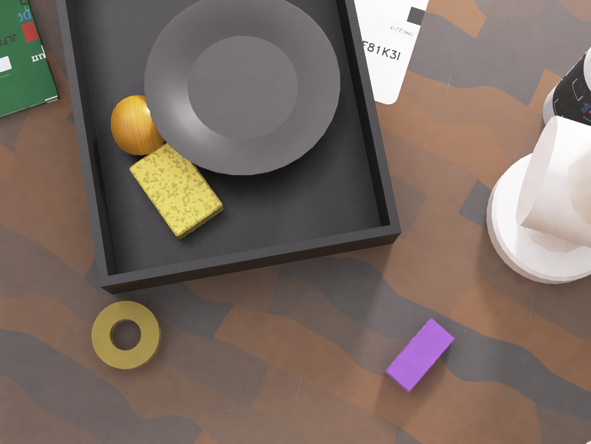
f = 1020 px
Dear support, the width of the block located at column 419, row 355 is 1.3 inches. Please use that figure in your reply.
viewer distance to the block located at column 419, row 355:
41 inches
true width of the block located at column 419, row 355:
1.3 inches
